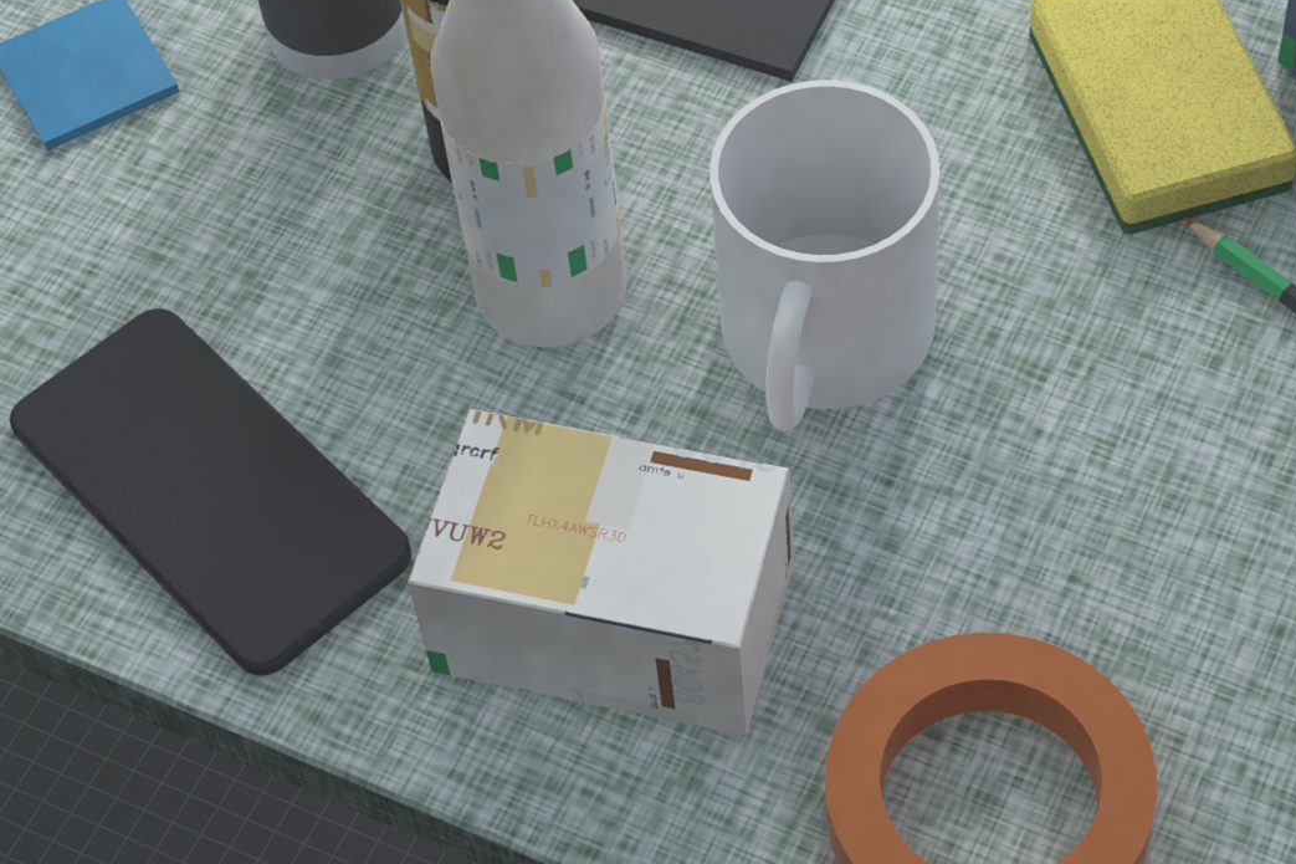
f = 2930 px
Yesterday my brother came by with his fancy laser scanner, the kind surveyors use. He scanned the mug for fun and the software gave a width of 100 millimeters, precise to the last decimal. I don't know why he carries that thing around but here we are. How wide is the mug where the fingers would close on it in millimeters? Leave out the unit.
100
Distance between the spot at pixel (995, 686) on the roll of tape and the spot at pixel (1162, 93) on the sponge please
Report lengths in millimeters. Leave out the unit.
337
